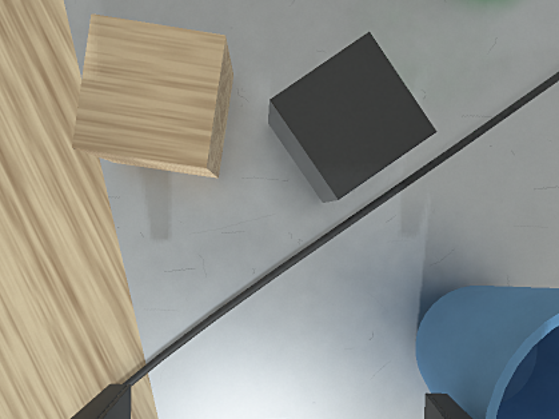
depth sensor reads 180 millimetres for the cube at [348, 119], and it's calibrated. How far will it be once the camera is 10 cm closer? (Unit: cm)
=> 8 cm.
